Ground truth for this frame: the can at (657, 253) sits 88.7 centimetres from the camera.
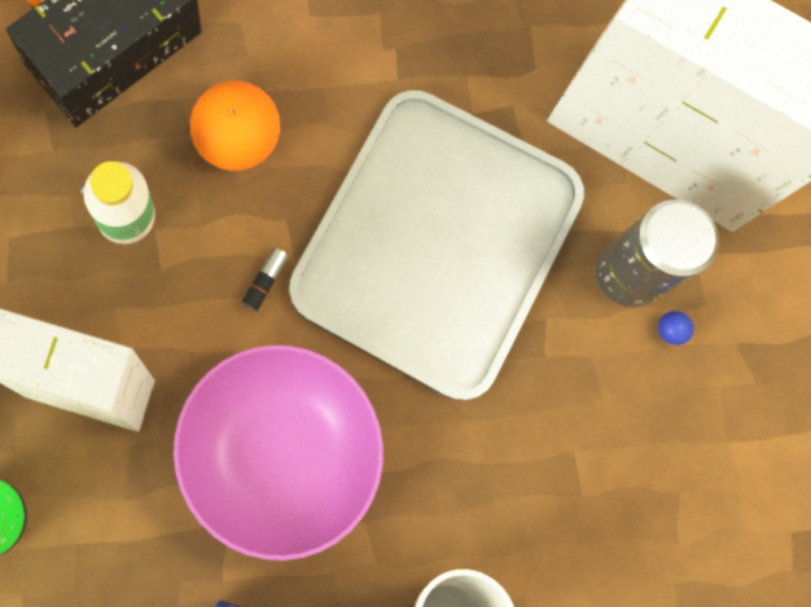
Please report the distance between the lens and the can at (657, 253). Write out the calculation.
Depth = 88.7 cm, as given
There's nothing to calculate: the depth is 88.7 cm.
